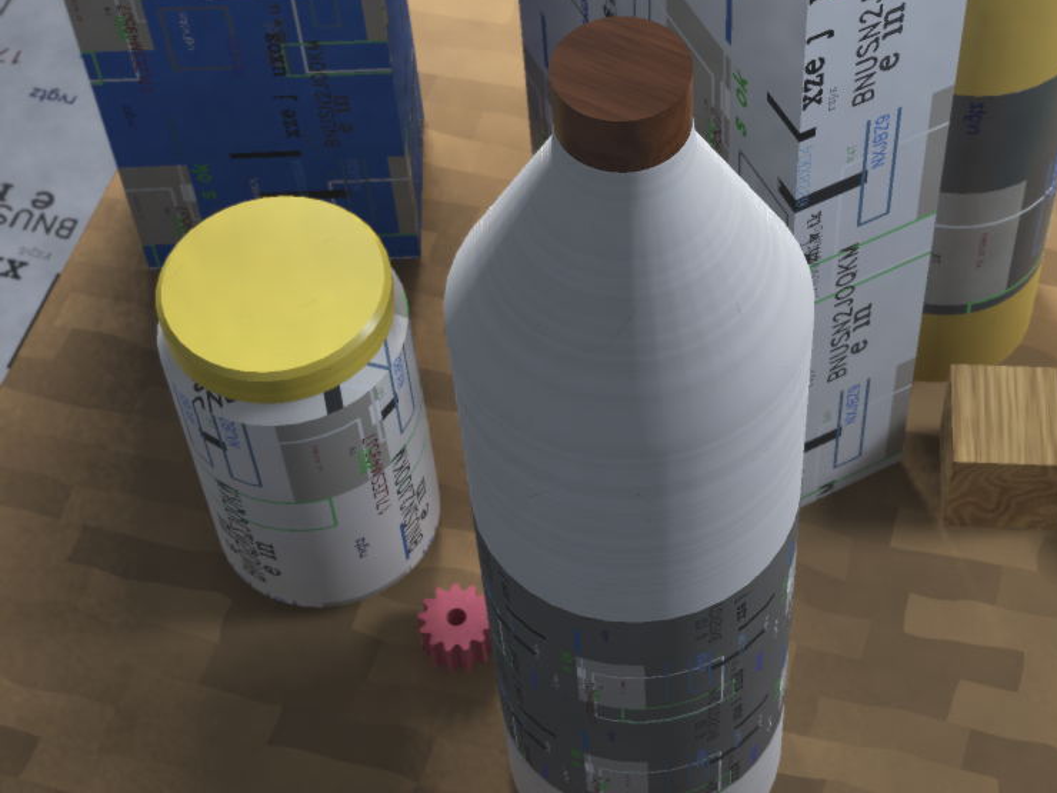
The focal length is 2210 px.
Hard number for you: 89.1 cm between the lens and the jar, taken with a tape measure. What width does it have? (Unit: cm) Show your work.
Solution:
Depth ≈ 89.1 cm (your figure)
Endpoints: (187, 438), (417, 364)
Span in the image = √((417 - 187)² + (438 - 364)²) = 242 px
True span = depth · span in the image / focal length = 89.1 · 242 / 2210 = 9.8 cm
